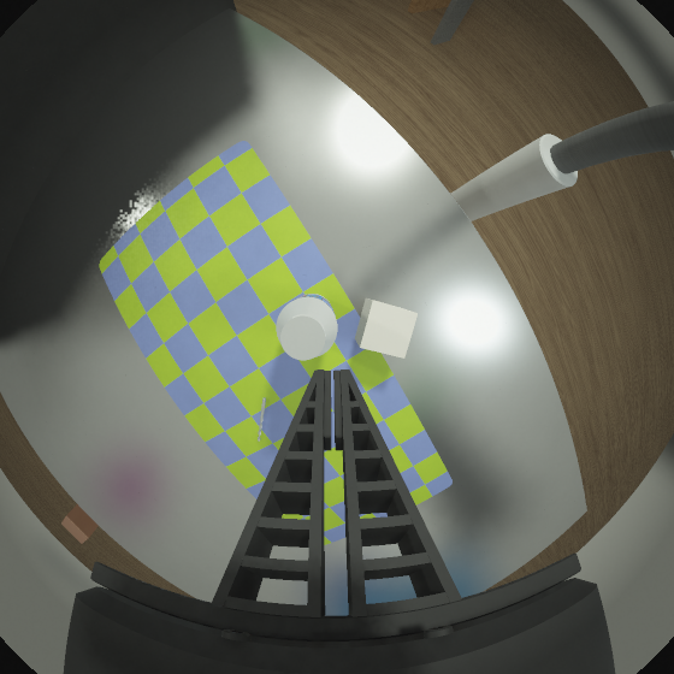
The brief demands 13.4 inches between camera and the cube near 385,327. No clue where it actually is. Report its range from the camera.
10.9 inches
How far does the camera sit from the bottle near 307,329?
7.2 inches
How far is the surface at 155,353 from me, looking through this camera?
12.5 inches
